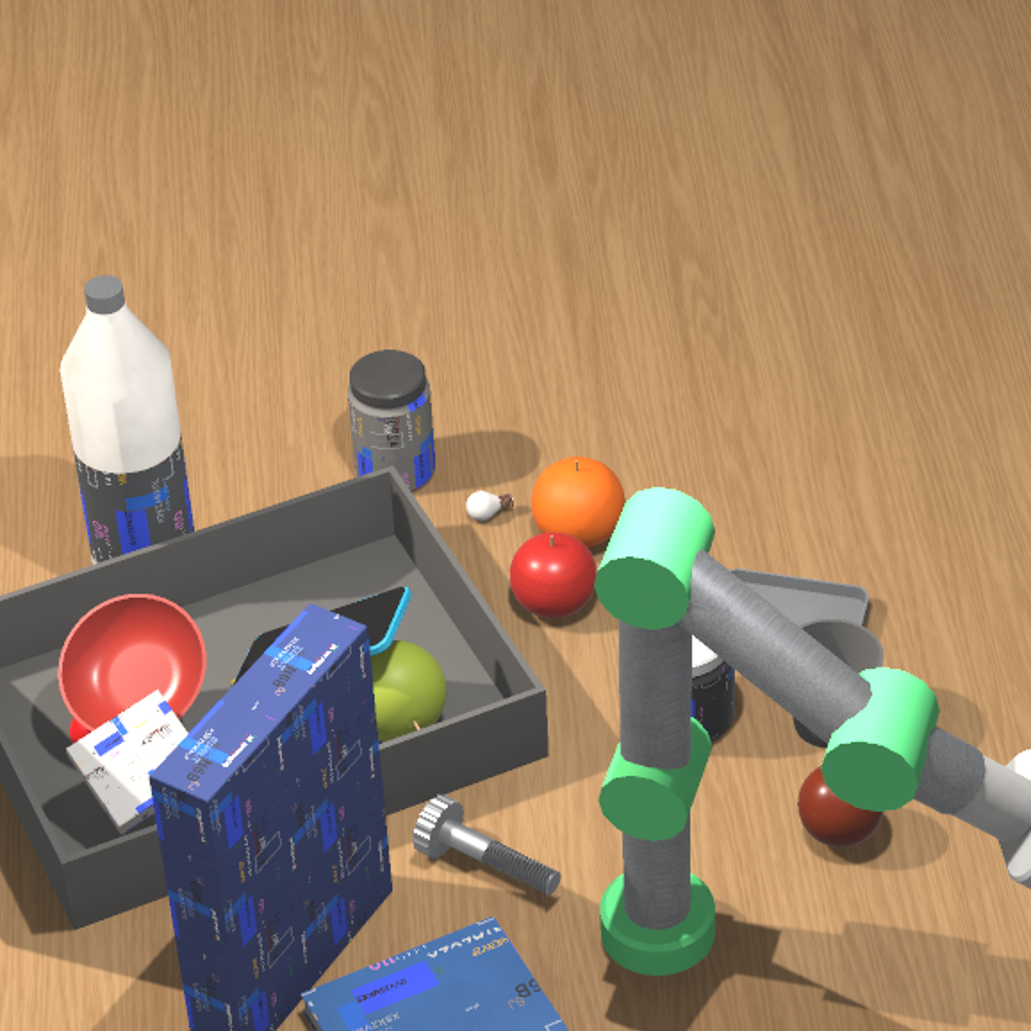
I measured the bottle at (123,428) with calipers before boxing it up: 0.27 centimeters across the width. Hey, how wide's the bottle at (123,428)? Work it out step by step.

0.27 centimeters can't be right, so I'll go by the picture.
Depth: about 271.2 cm
Opposite edges: (70, 424), (176, 406)
Apparent size = sqrt((176 - 70)^2 + (424 - 406)^2) = 108 px
Focal length: about 3390 px
True size = depth * apparent size / focal length = 271.2 * 108 / 3390 = 8.6 cm
